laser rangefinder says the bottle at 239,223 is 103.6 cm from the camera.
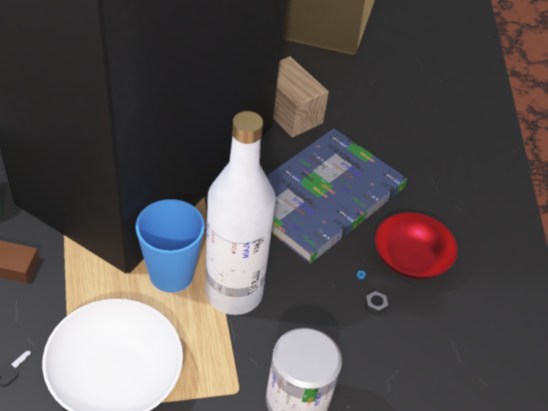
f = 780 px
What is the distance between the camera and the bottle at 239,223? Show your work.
Depth ≈ 103.6 cm, as given
Answer: 103.6 cm
